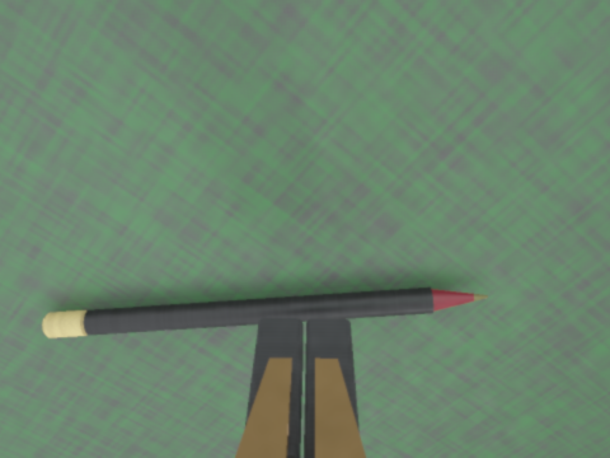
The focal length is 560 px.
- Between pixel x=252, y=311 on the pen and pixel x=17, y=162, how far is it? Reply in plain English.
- Measured point to point, pixel x=252, y=311 on the pen and pixel x=17, y=162 are 75 mm apart.
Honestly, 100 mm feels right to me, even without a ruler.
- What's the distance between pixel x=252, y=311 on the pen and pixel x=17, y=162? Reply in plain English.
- Between pixel x=252, y=311 on the pen and pixel x=17, y=162, the distance is 75 mm.
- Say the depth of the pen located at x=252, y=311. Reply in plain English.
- The depth at the pen located at x=252, y=311 is 162 mm.
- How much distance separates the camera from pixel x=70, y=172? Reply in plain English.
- The distance between the lens and pixel x=70, y=172 is 148 mm.
